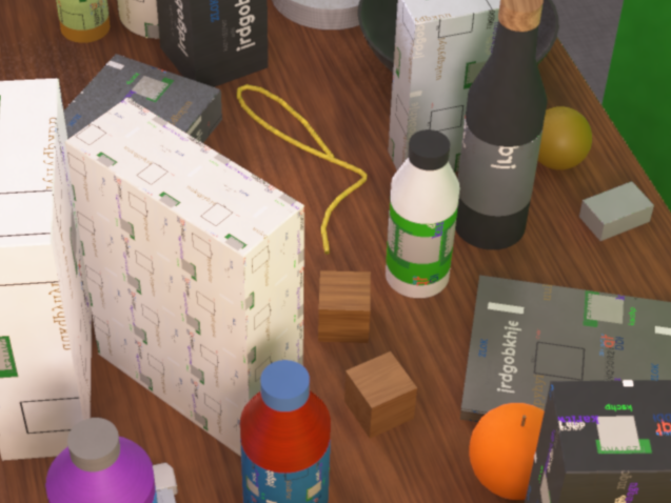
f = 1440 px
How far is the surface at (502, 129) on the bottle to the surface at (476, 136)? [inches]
1 inch.
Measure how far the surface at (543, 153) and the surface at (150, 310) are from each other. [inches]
15.3 inches.
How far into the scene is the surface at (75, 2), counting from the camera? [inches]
50.8 inches.
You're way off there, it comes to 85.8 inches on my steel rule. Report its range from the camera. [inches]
85.8 inches.
